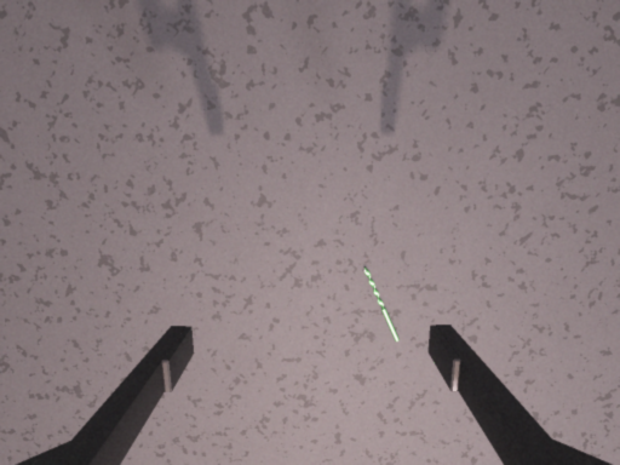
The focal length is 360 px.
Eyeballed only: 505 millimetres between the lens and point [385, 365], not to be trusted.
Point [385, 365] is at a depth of 265 millimetres.
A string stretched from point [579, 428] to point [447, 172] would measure 226 millimetres.
